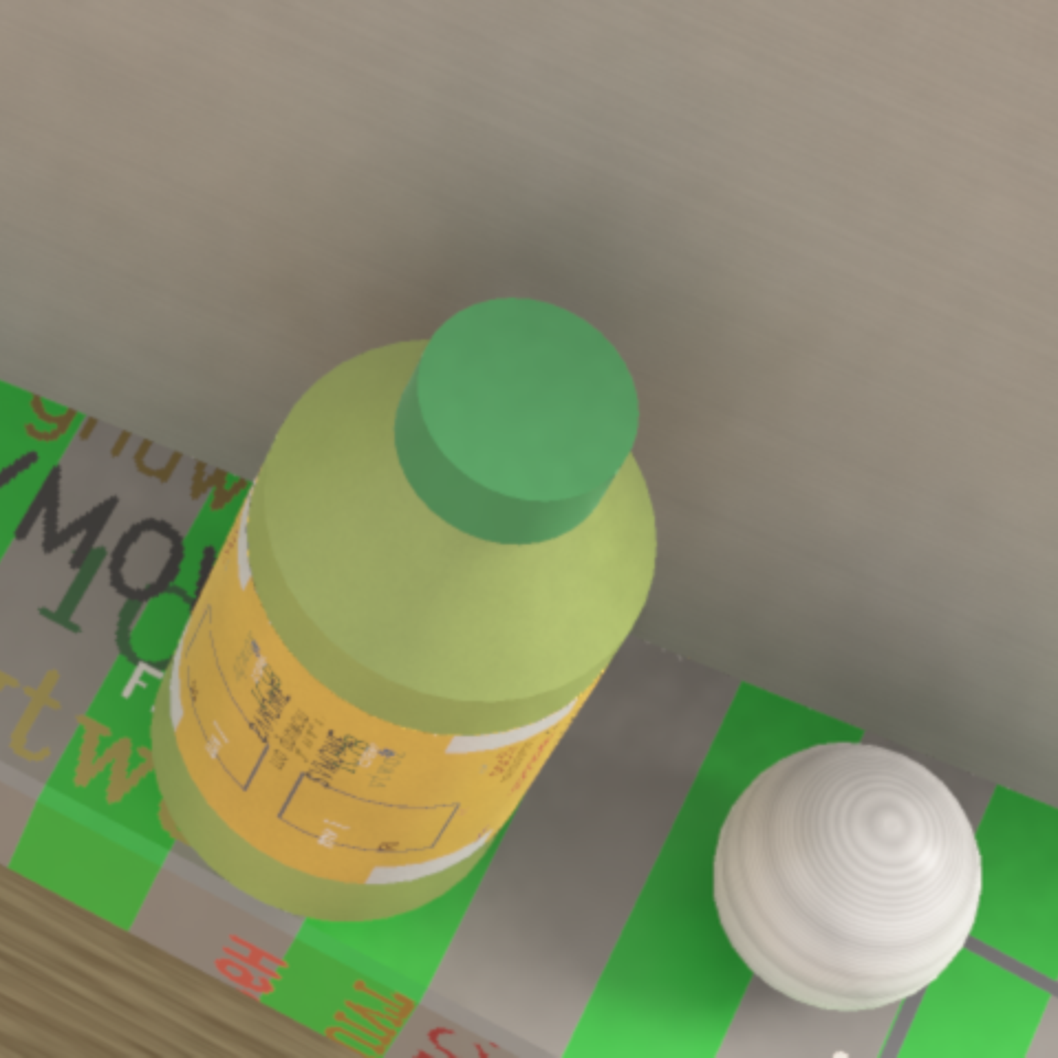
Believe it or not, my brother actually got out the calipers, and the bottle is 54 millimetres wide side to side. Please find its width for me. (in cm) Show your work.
Real size: about 5.4 cm (as stated)
No estimate is needed, so the answer is 5.4 cm.
